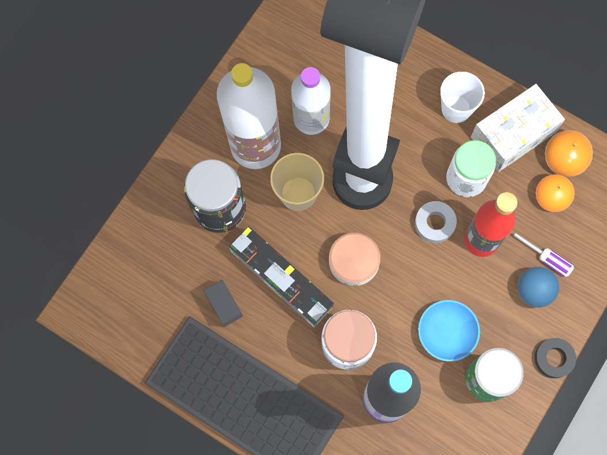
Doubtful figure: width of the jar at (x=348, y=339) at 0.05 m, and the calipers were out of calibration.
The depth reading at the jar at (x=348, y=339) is 1.52 m.
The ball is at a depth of 1.57 m.
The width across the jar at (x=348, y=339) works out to 0.08 m.
